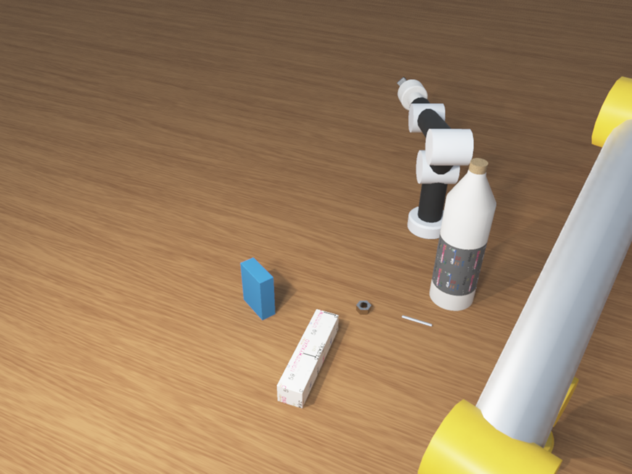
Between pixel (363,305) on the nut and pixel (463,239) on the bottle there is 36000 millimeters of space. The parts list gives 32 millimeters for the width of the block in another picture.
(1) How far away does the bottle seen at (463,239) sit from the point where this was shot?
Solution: ~1014 millimeters
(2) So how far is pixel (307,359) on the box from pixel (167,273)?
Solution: ~407 millimeters
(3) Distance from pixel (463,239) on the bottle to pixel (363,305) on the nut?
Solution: About 240 millimeters, going by the photo. Is 36000 millimeters a typo?
